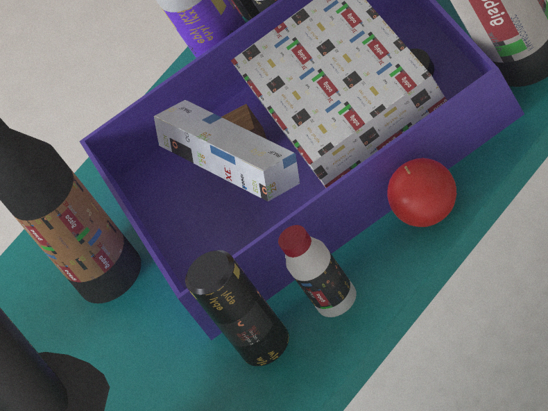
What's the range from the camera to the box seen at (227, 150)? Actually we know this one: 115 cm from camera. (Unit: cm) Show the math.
Depth = 115.0 cm (from the question)
Answer: 115.0 cm
